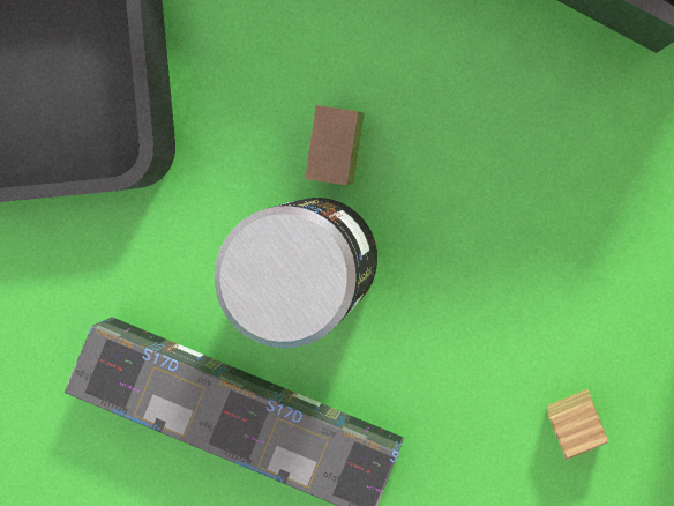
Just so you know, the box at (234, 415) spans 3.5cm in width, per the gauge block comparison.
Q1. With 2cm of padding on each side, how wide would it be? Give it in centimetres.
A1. 7.5

